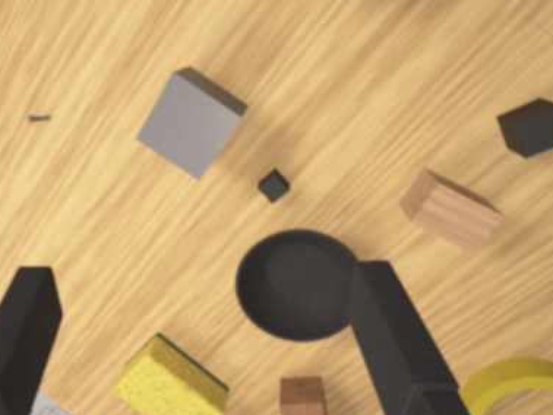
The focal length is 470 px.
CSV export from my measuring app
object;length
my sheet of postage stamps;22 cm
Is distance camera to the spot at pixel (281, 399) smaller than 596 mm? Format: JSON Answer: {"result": true}
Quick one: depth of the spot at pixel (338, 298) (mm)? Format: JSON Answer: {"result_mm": 401}
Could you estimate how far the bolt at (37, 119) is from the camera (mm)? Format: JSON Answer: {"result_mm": 363}
